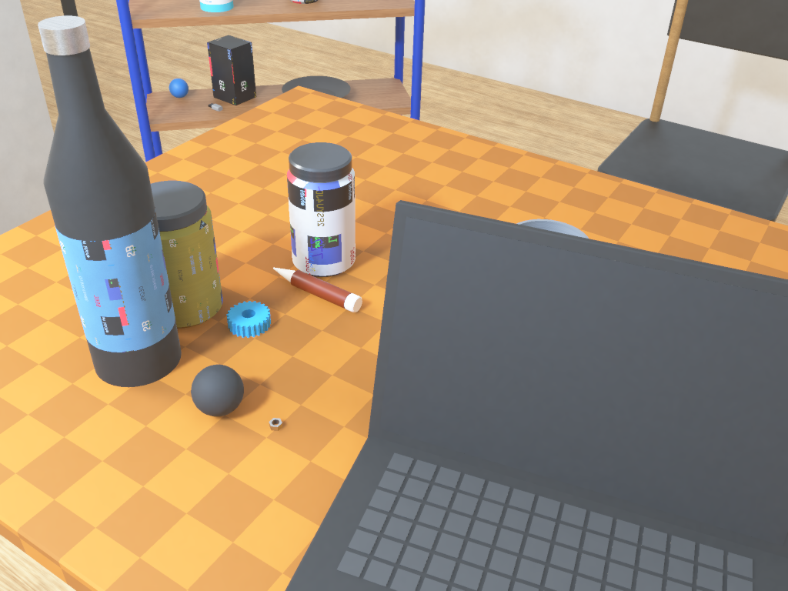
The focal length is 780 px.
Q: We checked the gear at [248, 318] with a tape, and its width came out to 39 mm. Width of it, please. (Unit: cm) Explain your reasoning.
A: Actual span = 3.9 cm (given)
Answer: 3.9 cm
